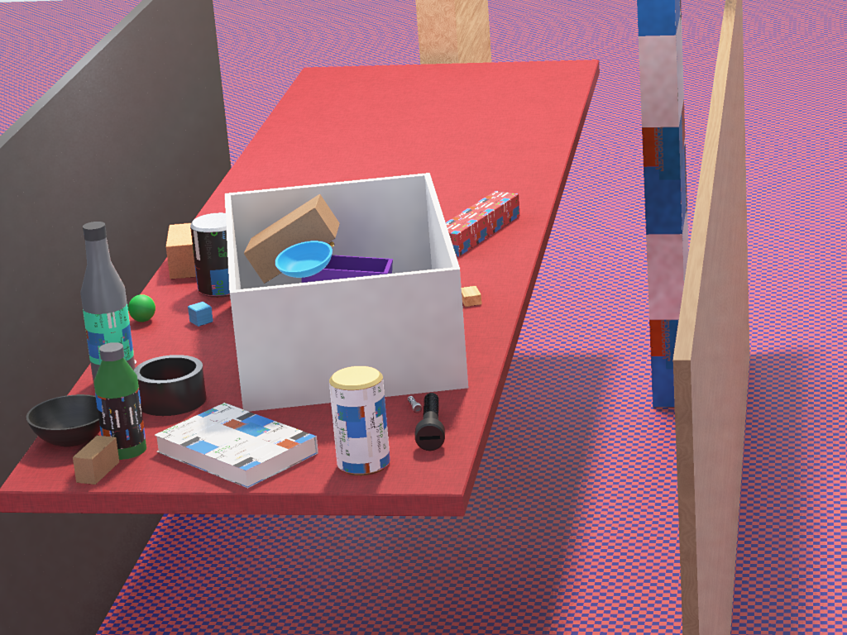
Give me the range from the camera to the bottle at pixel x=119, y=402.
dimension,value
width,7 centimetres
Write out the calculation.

Physical span = 7.0 cm (your figure)
Opposite edges: (96, 403), (140, 398)
Span in the image = √((140 - 96)² + (403 - 398)²) = 44 px
Focal length ≈ 2280 px
Depth = focal length · physical span / span in the image = 2280 · 7.0 / 44 = 362.7 cm
